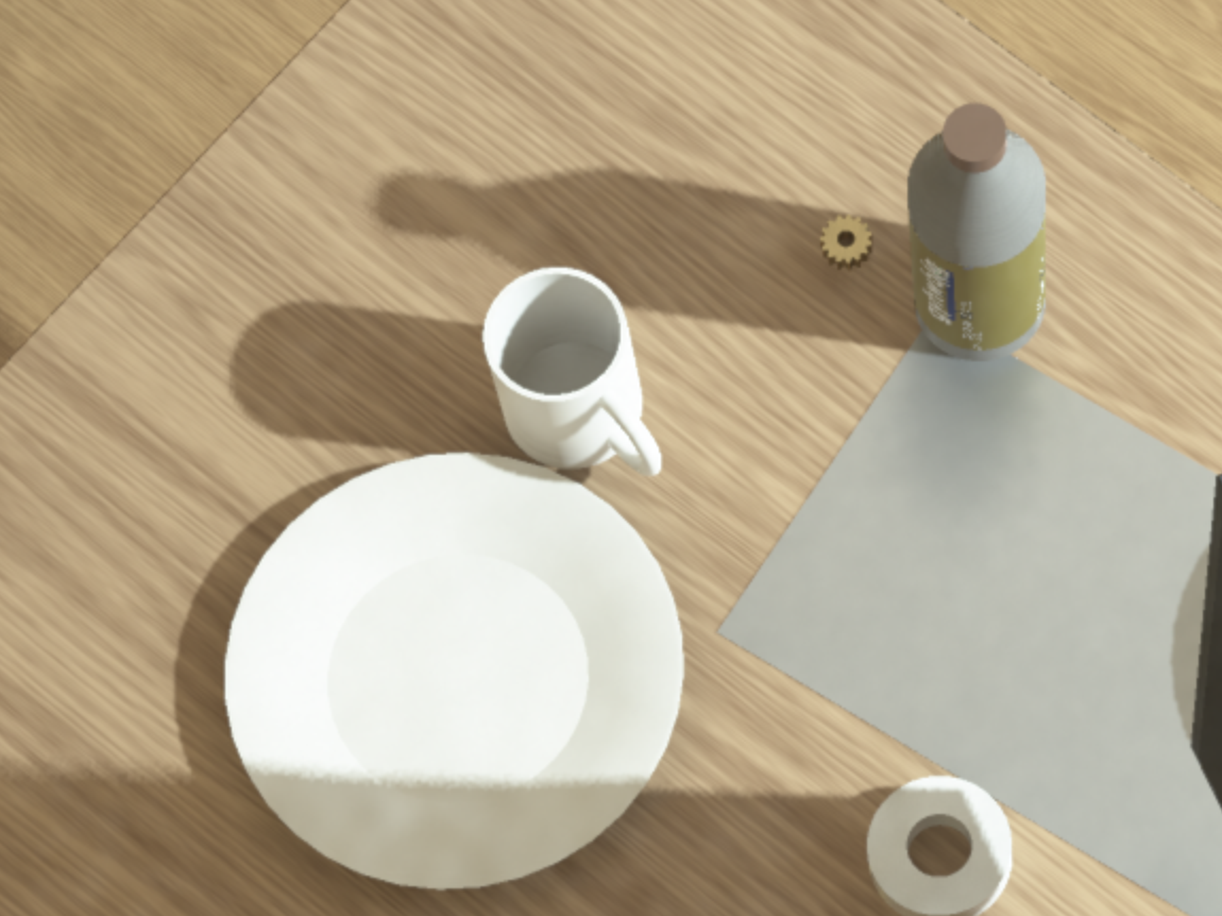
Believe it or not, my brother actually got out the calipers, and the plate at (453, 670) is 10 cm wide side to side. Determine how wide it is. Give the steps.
Actual size ≈ 10.0 cm (from the question)
There's nothing to calculate: the width is 10.0 cm.
